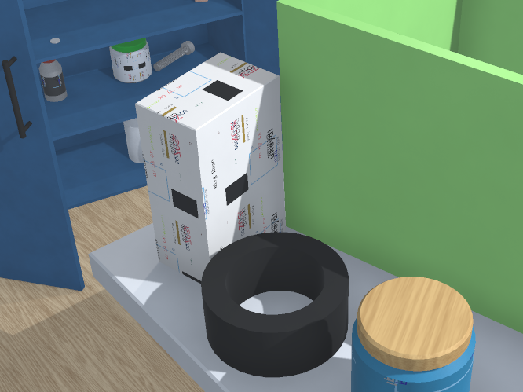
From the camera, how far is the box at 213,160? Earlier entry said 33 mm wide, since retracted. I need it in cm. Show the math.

Real size ≈ 11.2 cm
Opposite edges: (146, 177), (282, 157)
Apparent size = √((282 − 146)² + (177 − 157)²) = 137 px
Focal length ≈ 970 px
Depth = focal length × real size ÷ apparent size = 970 × 11.2 ÷ 137 = 79.3 cm
